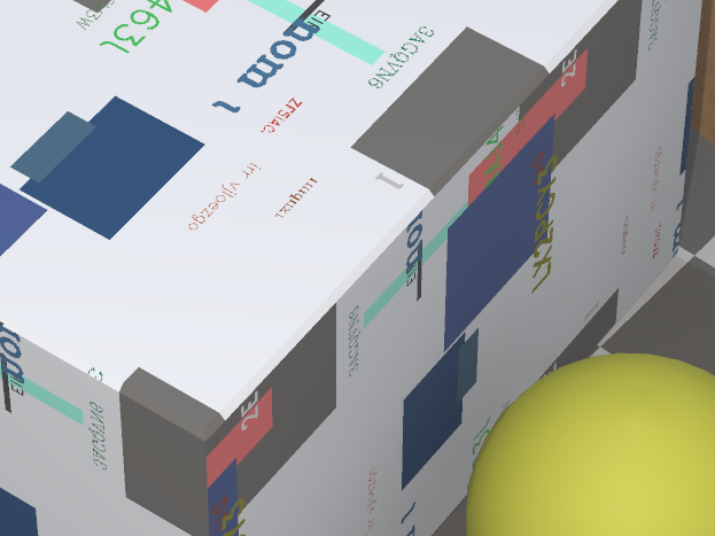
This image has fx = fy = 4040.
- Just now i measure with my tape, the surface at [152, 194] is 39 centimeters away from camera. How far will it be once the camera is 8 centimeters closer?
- That comes to 31 centimeters.
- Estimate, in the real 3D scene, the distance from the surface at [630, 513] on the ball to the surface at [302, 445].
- 3.4 centimeters
